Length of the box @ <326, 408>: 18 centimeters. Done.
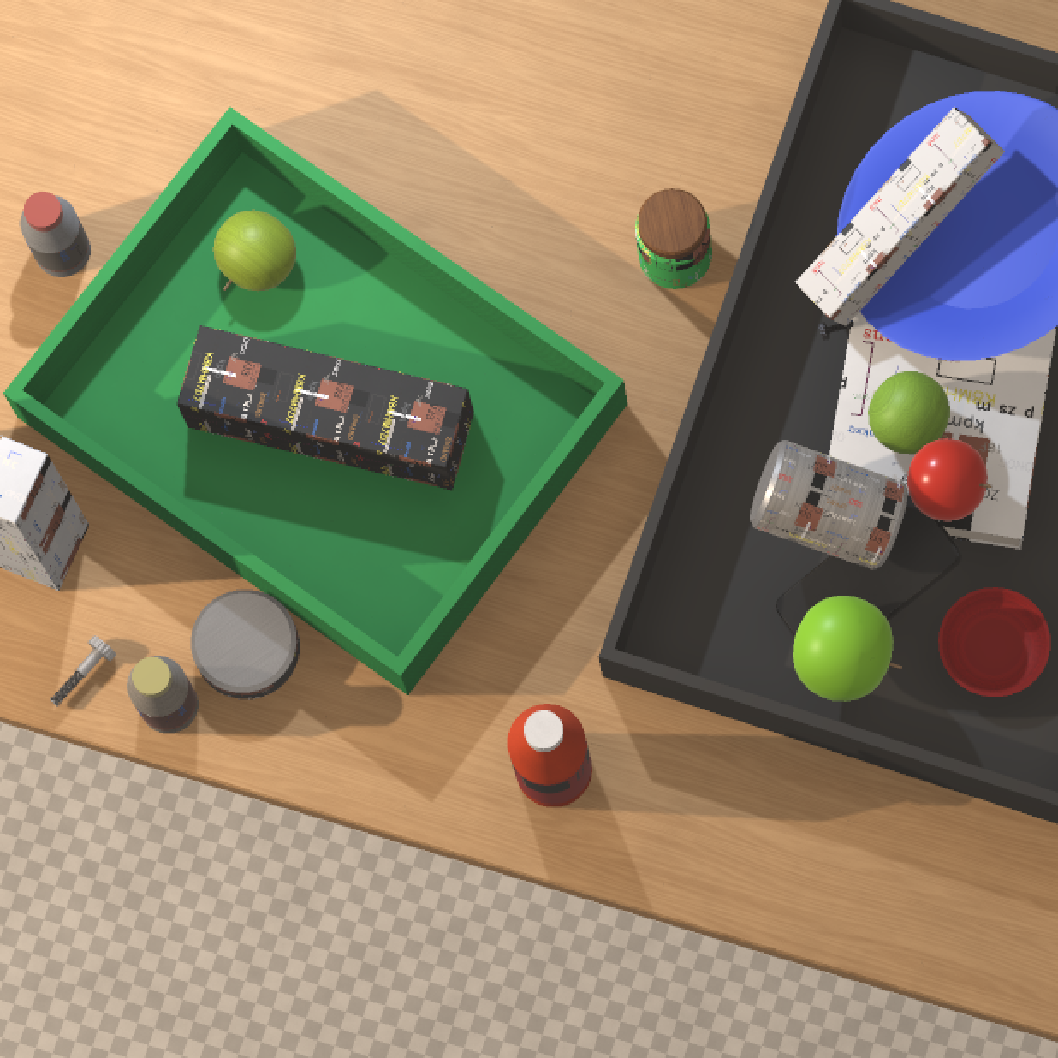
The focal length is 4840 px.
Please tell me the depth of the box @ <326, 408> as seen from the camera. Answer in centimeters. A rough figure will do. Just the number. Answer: 301
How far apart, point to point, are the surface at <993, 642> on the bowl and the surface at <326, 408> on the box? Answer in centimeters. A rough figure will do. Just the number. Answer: 44
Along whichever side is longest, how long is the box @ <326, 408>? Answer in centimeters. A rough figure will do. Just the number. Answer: 18
